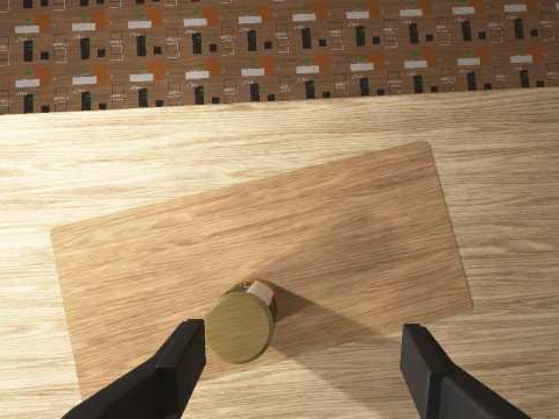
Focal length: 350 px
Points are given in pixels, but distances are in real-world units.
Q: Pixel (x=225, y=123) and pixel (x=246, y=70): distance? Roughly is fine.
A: Around 73 centimeters
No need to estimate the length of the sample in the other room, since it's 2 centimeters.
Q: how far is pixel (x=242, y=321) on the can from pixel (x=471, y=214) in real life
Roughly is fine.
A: Around 32 centimeters
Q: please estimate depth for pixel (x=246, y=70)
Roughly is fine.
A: Around 112 centimeters
